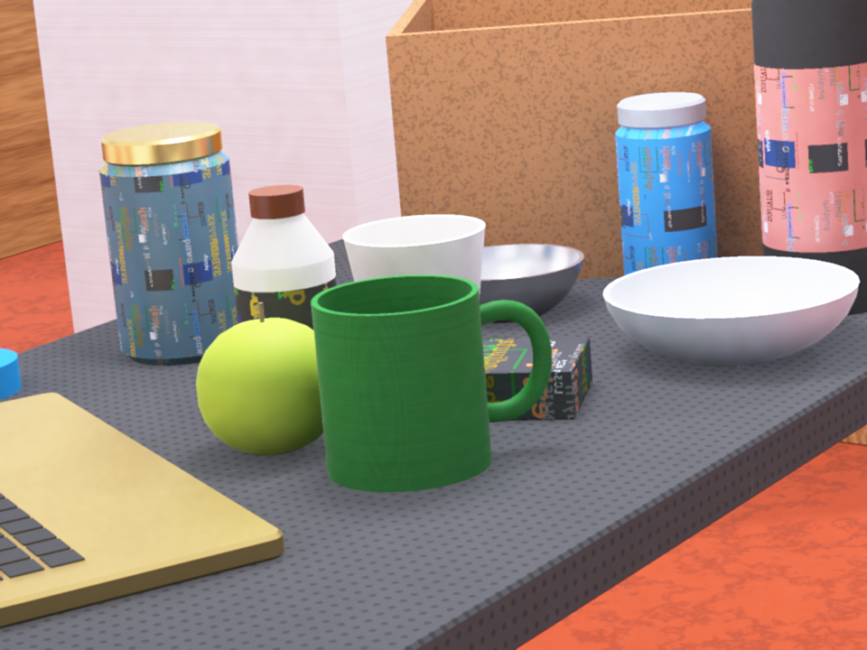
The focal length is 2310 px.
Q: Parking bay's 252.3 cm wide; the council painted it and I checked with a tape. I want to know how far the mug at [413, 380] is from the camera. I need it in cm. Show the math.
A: Physical size ≈ 11.9 cm
Edges: (320, 391), (551, 369)
Size in the image = √((551 - 320)² + (391 - 369)²) = 232 px
Distance = focal length × physical size / size in the image = 2310 × 11.9 / 232 = 118.5 cm
